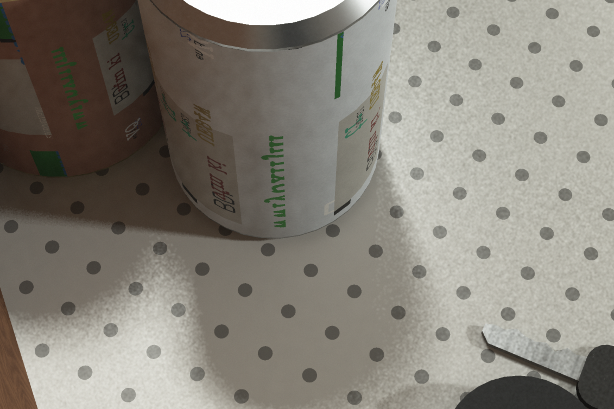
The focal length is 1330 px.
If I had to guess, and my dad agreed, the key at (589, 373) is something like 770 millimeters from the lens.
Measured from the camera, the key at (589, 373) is 392 millimeters away.
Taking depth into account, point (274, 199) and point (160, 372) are 63 millimeters apart.
